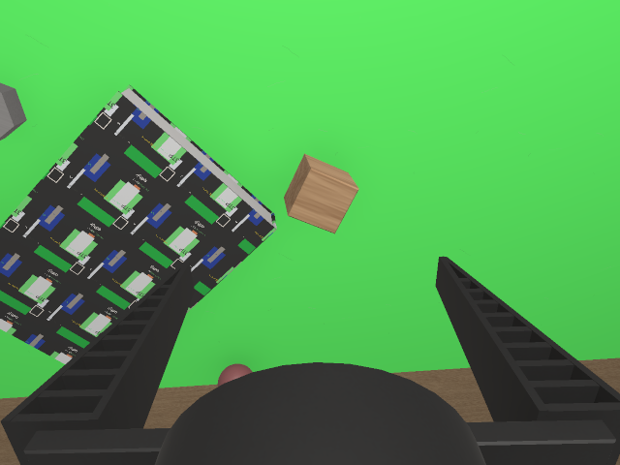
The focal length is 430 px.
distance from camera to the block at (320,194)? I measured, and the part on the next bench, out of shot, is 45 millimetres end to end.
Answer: 331 millimetres
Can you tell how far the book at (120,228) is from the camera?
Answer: 331 millimetres
